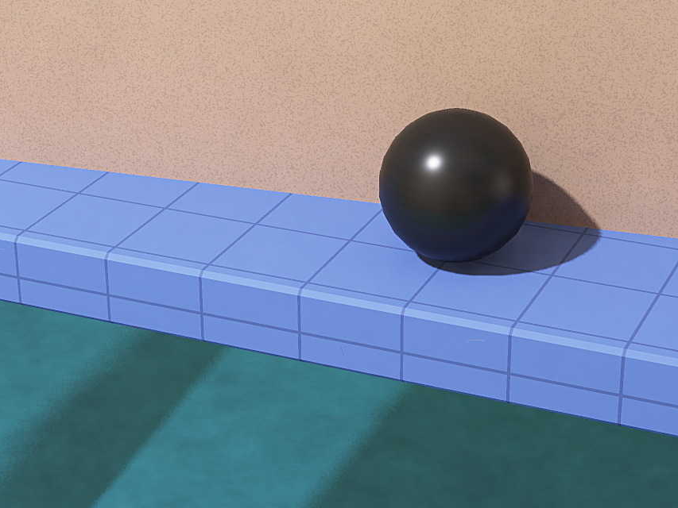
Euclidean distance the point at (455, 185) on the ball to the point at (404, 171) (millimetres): 20
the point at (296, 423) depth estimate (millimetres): 2016
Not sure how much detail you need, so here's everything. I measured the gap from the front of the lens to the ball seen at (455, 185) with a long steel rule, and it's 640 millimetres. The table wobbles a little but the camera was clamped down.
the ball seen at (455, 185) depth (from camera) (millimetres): 640
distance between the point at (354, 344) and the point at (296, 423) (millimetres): 1369
